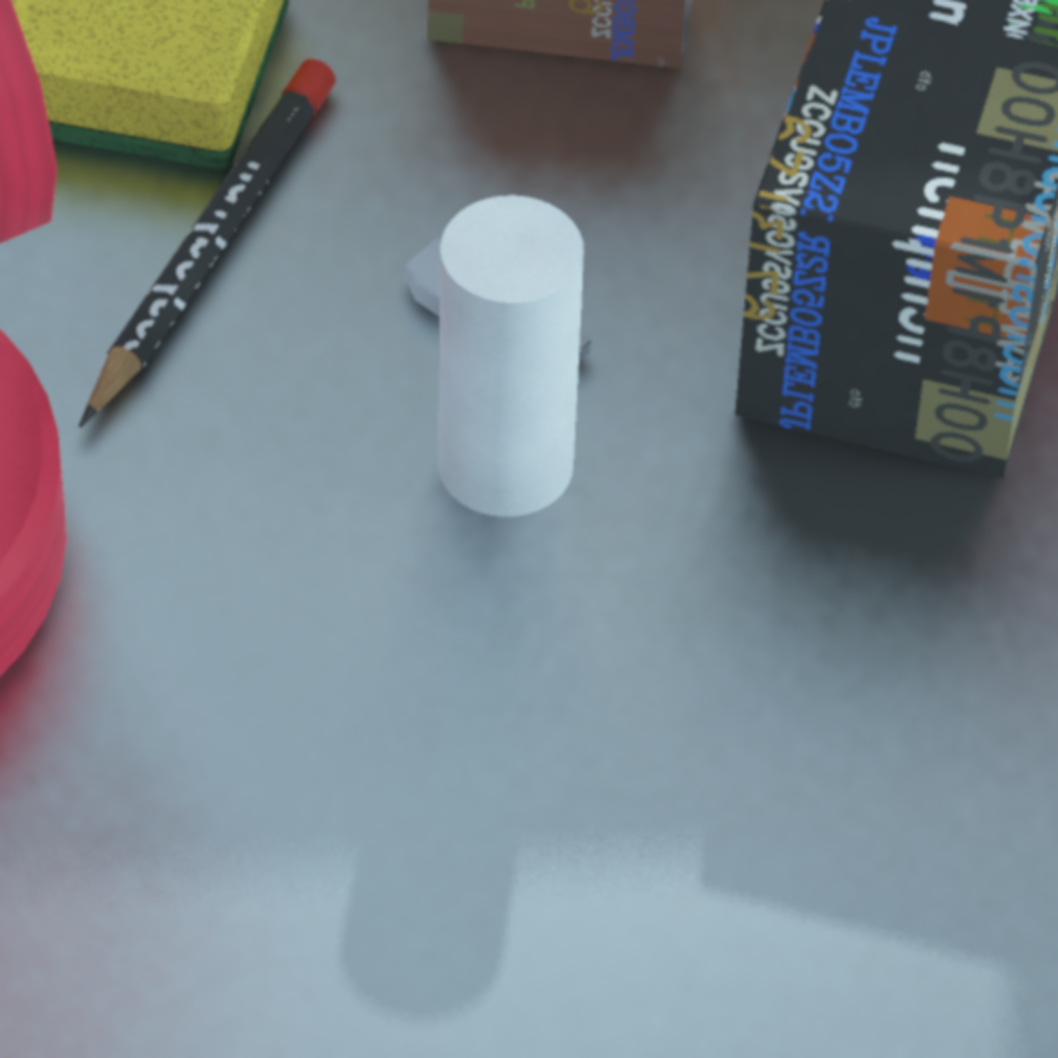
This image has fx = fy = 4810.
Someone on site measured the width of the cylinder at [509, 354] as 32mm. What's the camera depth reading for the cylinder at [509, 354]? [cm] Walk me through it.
Actual span = 3.2 cm (your figure)
Endpoints: (441, 355), (577, 357)
Span in the image = sqrt((577 - 441)^2 + (357 - 355)^2) = 136 px
Depth = focal length * actual span / span in the image = 4810 * 3.2 / 136 = 113.2 cm
